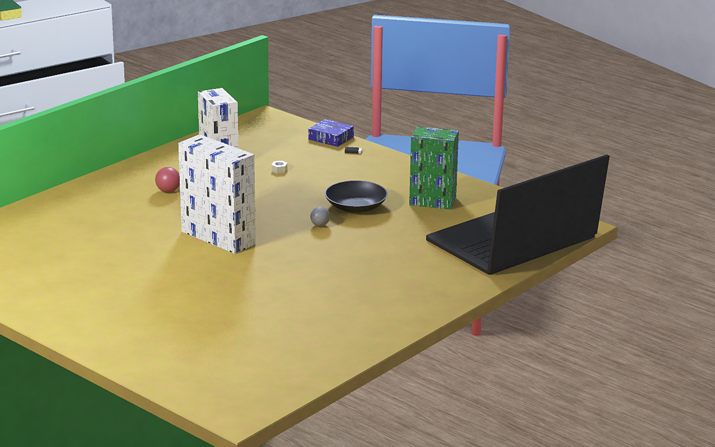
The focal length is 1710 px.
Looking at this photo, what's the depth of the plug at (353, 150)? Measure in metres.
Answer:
Roughly 4 m
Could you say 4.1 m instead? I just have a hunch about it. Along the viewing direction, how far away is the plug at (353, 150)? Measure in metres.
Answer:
Roughly 4 m
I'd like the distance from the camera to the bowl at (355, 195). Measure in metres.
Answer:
Roughly 3.8 m
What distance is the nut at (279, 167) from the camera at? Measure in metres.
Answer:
Roughly 3.9 m
